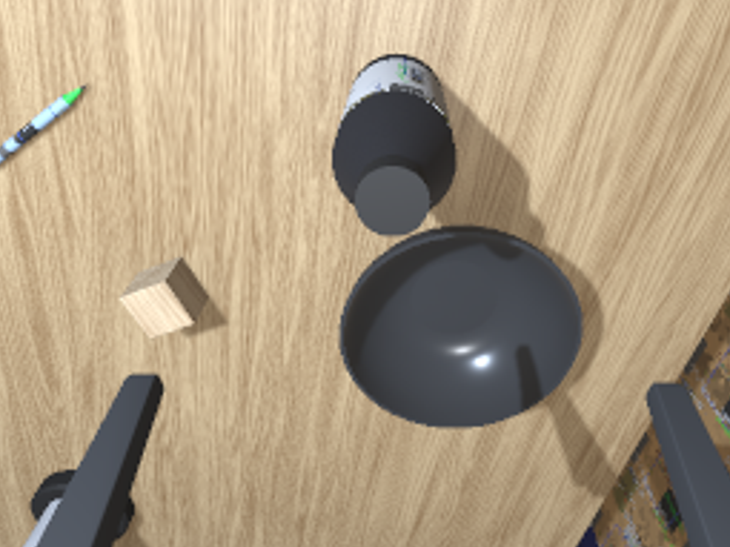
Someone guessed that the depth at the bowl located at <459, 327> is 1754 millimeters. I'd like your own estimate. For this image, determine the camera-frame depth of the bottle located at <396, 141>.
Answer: 245 millimeters
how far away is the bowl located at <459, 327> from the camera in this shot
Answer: 436 millimeters
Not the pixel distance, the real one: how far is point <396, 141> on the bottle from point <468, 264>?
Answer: 181 millimeters
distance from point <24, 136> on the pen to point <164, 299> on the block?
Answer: 129 millimeters
